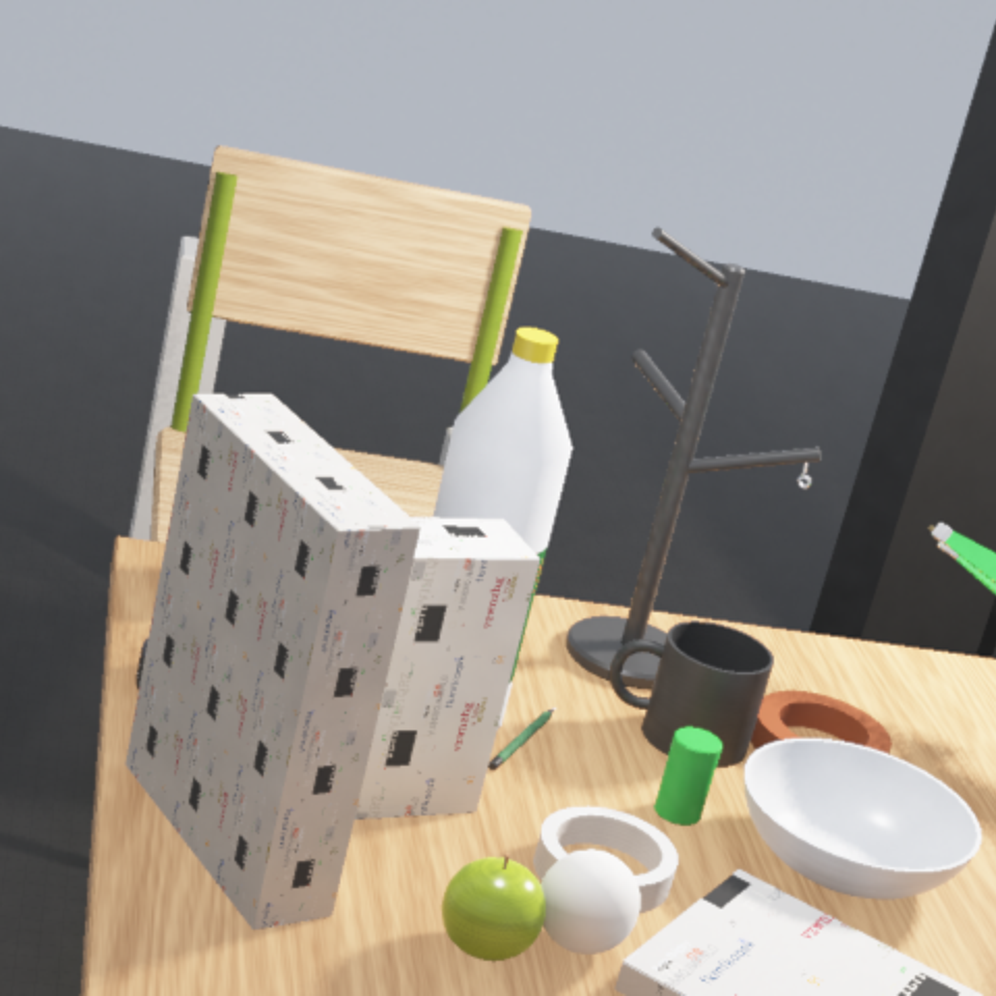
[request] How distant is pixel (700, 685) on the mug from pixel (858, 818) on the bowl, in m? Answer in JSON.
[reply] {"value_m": 0.16}
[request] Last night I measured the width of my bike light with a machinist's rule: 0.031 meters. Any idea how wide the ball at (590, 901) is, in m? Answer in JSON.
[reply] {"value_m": 0.06}
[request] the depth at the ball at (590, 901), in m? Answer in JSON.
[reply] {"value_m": 1.36}
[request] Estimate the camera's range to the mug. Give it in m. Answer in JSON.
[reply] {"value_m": 1.65}
